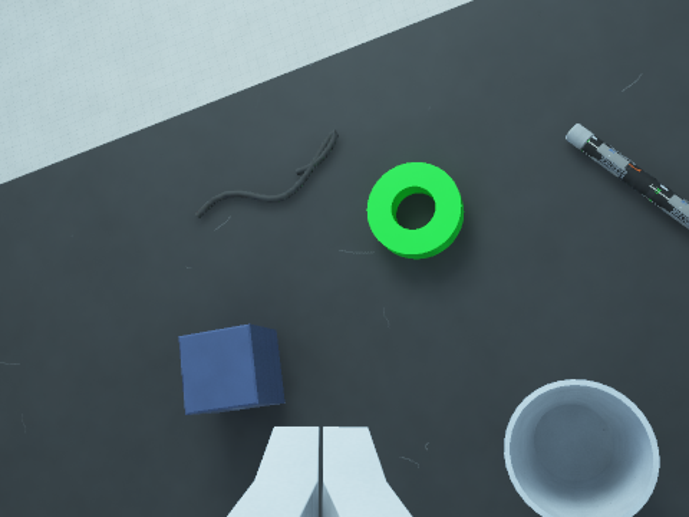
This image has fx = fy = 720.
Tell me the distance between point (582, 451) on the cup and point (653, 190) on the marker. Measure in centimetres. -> 17.7
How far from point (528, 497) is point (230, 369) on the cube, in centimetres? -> 21
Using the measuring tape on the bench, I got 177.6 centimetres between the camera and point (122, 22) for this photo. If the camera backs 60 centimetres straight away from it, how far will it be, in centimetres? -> 237.6
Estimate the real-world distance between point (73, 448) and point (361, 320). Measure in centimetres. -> 25.9
